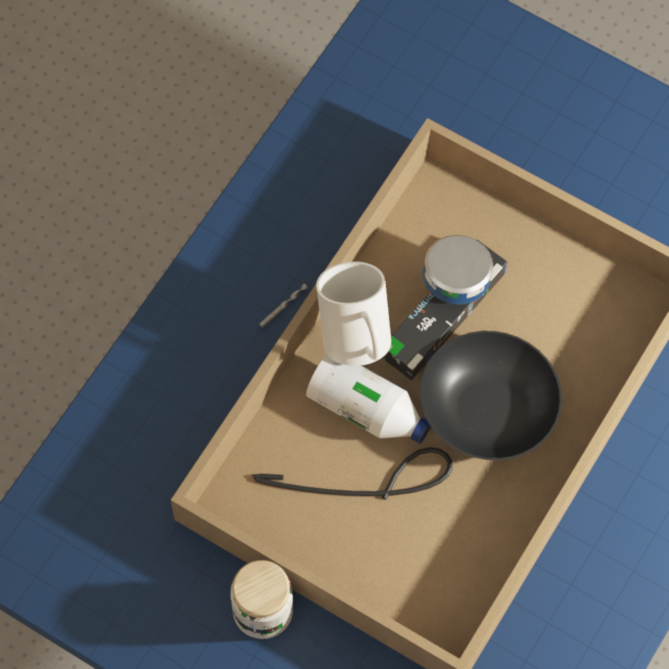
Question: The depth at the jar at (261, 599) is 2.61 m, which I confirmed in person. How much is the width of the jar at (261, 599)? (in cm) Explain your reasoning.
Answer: Depth ≈ 261.0 cm (from the question)
Edges: (231, 601), (292, 598)
Size in pixels = √((292 − 231)² + (601 − 598)²) = 61 px
Focal length ≈ 2260 px
Physical size = depth × size in pixels / focal length = 261.0 × 61 / 2260 = 7.0 cm
